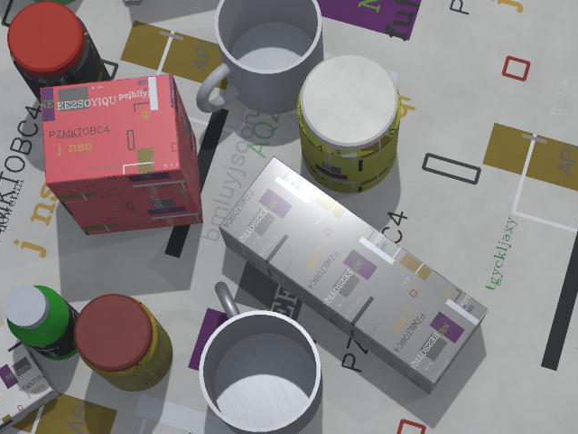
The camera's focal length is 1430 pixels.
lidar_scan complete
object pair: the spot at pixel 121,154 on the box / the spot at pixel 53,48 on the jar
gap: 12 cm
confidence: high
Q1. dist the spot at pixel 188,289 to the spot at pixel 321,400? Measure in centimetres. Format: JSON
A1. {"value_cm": 15.7}

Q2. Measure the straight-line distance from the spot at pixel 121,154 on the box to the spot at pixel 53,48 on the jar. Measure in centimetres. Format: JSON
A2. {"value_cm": 12}

